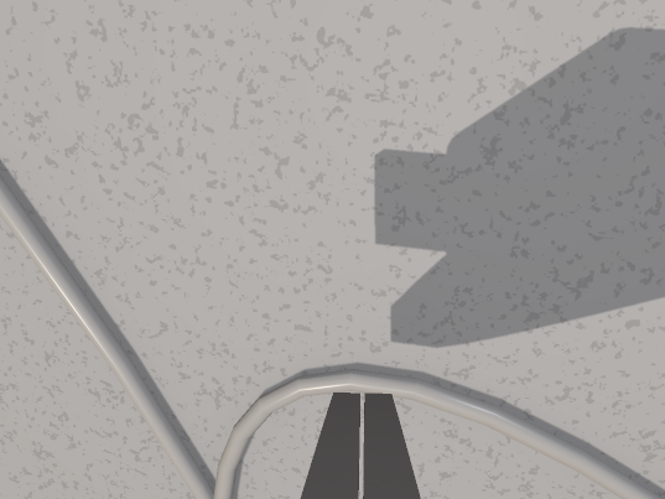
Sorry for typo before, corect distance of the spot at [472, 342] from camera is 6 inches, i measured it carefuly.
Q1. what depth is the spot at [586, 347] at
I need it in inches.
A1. 5.8 inches

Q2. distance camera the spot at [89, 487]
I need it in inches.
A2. 8.1 inches

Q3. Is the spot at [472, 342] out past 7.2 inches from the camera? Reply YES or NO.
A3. NO

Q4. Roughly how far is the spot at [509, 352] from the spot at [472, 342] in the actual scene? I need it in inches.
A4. 0.4 inches

